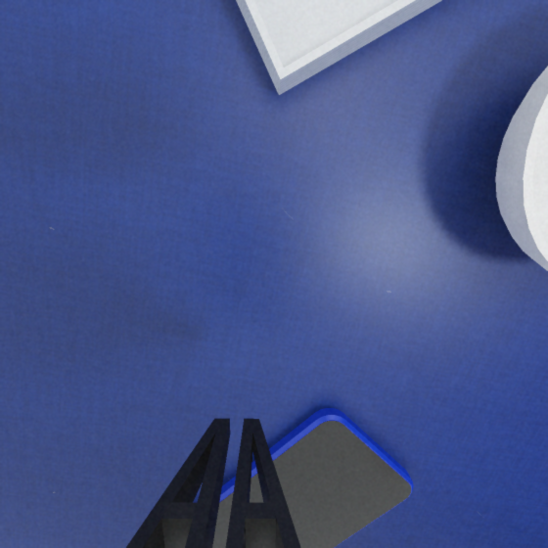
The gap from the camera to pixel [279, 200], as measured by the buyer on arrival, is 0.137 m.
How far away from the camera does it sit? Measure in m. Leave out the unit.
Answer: 0.137
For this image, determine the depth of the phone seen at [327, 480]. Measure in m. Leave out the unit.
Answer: 0.173
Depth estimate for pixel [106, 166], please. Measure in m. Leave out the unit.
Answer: 0.132
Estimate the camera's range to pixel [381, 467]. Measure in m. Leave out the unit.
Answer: 0.171
